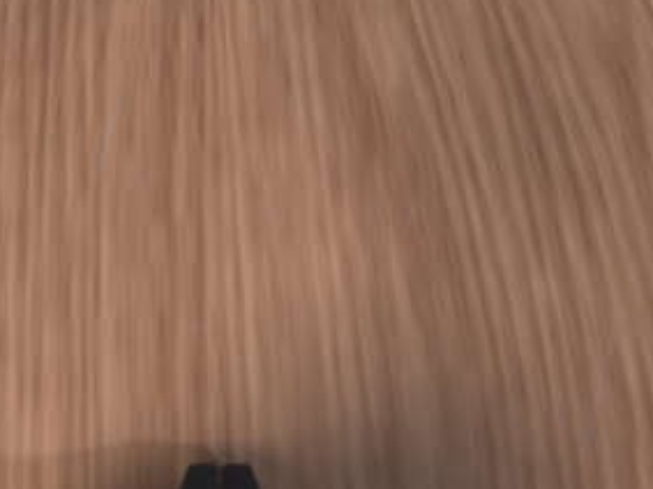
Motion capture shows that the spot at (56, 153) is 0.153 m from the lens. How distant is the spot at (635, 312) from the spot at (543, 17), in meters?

0.073 m

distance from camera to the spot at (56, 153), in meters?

0.153 m

